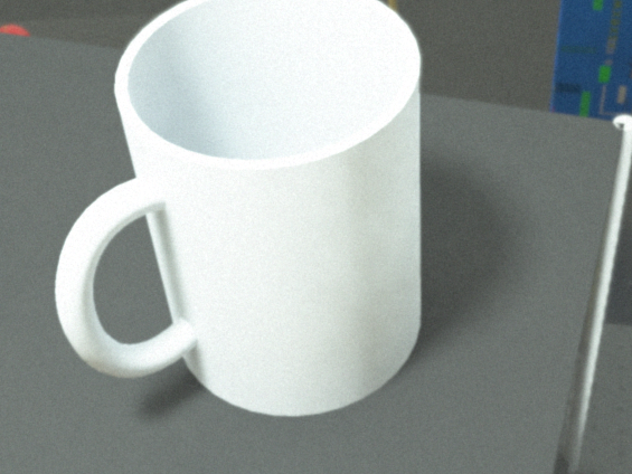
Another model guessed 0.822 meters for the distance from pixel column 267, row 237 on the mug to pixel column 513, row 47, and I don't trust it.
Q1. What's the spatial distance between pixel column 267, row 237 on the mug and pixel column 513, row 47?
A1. 2.196 meters

